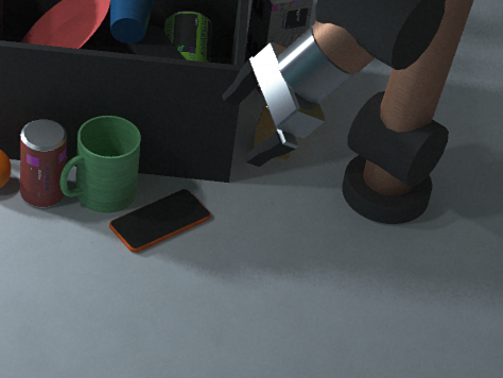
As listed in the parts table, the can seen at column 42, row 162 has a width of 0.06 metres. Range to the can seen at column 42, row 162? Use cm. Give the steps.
Actual span = 6.0 cm, as given
Edges: (20, 163), (65, 163)
Span in the image = 65 − 20 = 45 px
Focal length ≈ 1610 px
Depth = focal length × actual span / span in the image = 1610 × 6.0 / 45 = 214.7 cm
